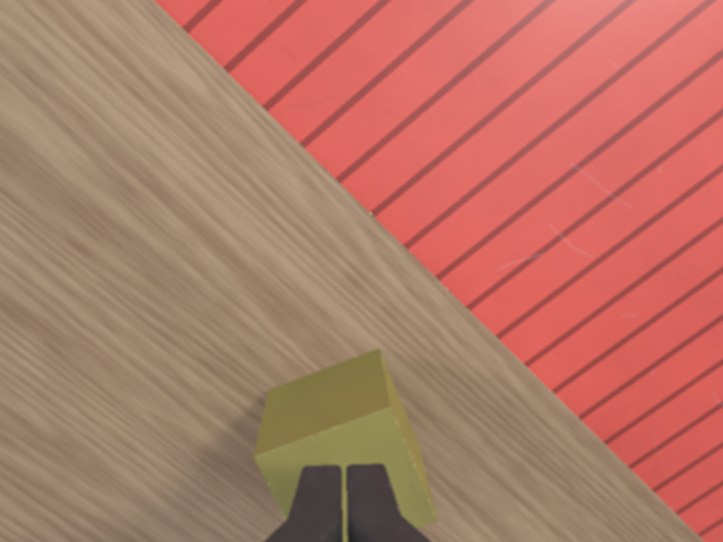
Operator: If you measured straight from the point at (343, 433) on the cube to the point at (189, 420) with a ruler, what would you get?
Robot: 6.3 cm
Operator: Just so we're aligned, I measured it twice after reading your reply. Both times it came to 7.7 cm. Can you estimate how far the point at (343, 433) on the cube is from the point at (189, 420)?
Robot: 7.7 cm
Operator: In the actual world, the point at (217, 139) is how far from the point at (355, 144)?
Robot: 4.6 cm
